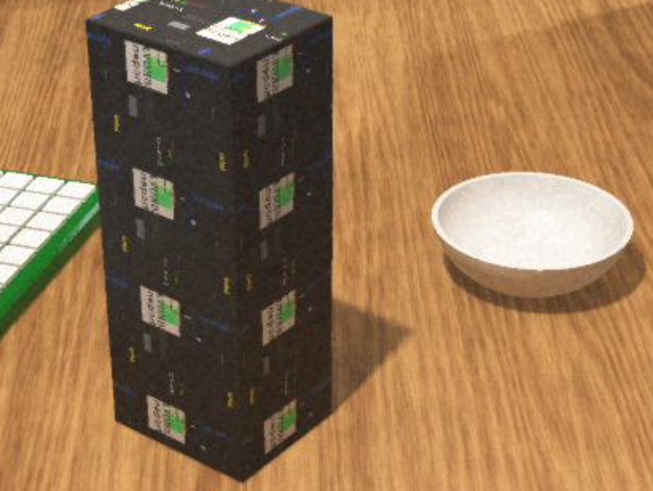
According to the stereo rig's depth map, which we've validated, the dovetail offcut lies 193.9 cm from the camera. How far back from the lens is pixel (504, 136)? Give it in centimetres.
103.3
